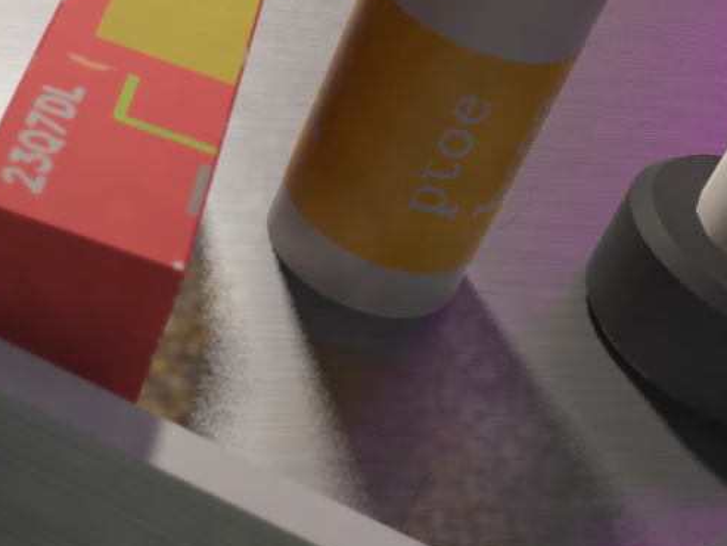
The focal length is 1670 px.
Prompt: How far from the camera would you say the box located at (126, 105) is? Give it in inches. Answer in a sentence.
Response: I'd say 10.9 inches.

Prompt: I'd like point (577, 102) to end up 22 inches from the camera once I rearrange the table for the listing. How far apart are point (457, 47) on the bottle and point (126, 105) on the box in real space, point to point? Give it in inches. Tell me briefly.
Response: roughly 4.4 inches

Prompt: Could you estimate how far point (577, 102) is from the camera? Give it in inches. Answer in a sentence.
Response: I'd estimate 21.1 inches.

